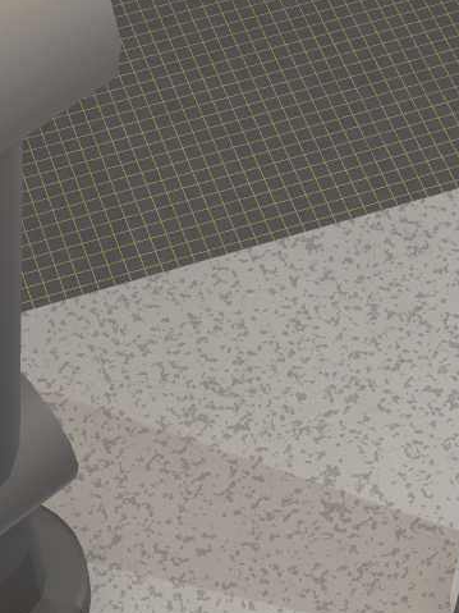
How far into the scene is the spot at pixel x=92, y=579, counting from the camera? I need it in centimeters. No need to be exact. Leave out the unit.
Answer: 109
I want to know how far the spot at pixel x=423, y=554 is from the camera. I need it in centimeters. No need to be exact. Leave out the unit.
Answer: 110
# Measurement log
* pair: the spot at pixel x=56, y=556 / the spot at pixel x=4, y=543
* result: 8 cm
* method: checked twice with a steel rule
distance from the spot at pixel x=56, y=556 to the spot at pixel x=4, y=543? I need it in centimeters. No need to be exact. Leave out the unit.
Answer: 8
